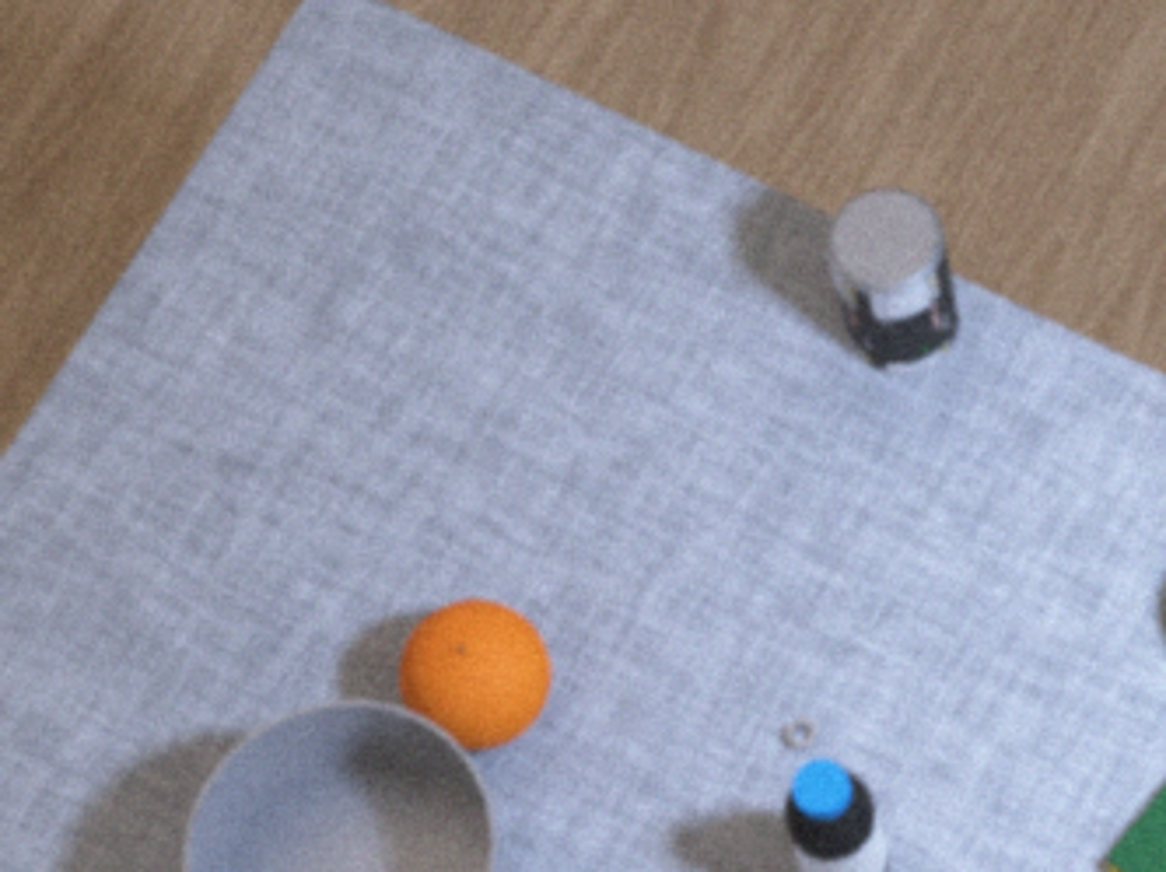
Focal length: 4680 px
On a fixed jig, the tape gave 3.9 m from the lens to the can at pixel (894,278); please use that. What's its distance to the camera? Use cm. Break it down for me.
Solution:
Distance from the camera ≈ 390.0 cm (as stated)
Answer: 390.0 cm
